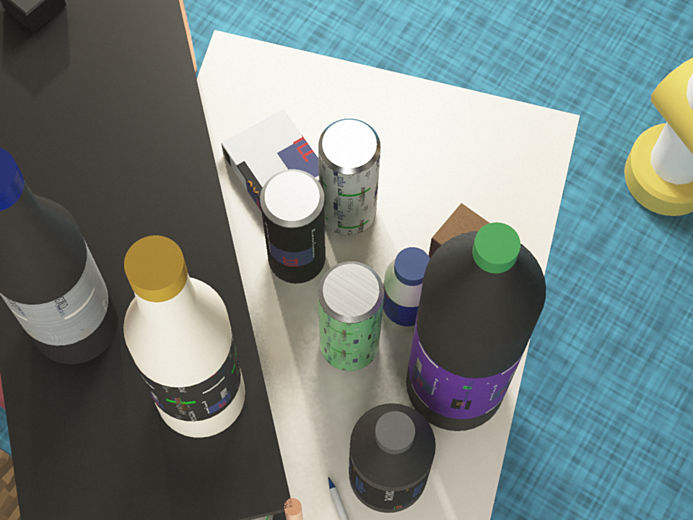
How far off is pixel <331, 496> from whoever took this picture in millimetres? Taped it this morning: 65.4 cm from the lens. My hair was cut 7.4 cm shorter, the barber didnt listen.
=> Measured from the camera, pixel <331, 496> is 654 millimeters away.
